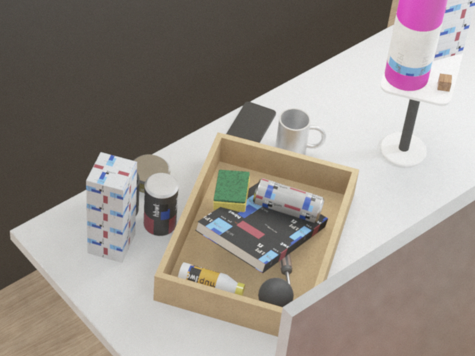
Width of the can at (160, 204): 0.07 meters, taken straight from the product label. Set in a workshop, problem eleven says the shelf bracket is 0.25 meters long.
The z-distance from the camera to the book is 2.78 meters.
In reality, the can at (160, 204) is 0.07 meters wide.
